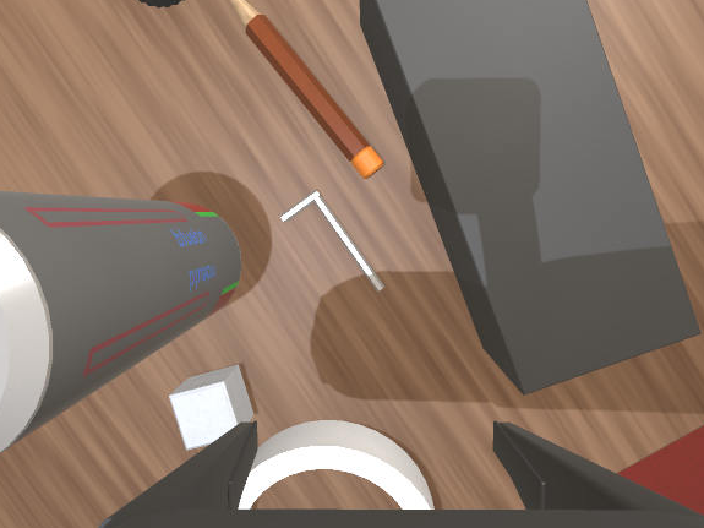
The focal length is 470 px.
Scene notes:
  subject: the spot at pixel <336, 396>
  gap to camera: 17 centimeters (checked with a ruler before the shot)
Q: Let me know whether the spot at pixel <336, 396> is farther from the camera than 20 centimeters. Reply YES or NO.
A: NO.
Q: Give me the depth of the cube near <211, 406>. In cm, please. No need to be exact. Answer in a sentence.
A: The camera is 15 centimeters from the cube near <211, 406>.
